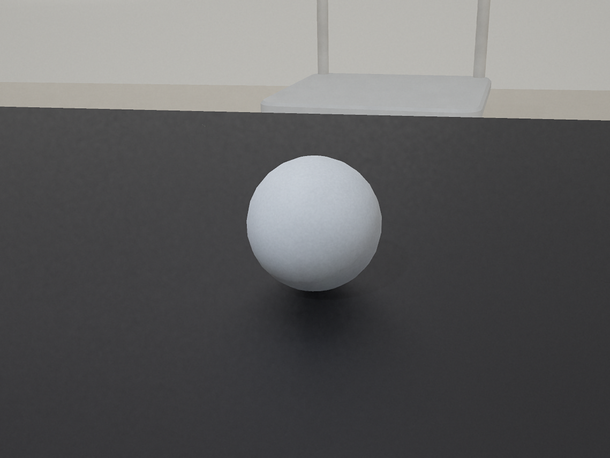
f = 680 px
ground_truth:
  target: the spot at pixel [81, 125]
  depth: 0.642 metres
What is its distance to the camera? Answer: 0.642 metres
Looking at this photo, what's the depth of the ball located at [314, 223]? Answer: 0.267 metres
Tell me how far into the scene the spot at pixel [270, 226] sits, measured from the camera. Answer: 0.273 metres
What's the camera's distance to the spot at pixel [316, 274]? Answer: 0.276 metres
